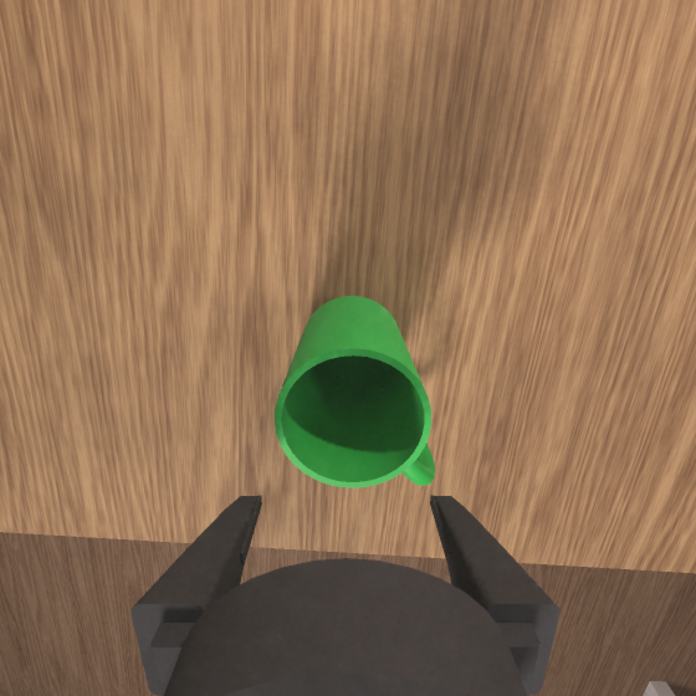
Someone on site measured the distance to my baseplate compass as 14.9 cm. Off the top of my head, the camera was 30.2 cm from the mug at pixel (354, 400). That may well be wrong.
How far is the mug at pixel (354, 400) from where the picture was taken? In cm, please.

25

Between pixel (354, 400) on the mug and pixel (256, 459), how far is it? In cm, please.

9.6

